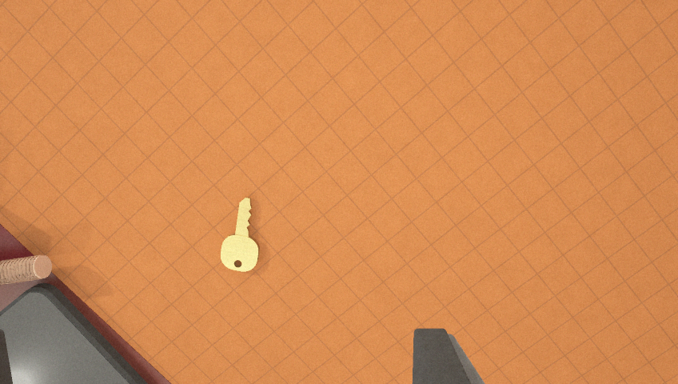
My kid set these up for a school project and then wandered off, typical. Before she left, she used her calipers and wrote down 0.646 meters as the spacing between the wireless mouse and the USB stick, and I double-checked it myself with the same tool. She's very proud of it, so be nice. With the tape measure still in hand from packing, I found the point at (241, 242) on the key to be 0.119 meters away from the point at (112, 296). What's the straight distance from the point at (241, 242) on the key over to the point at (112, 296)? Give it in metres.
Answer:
0.119 meters
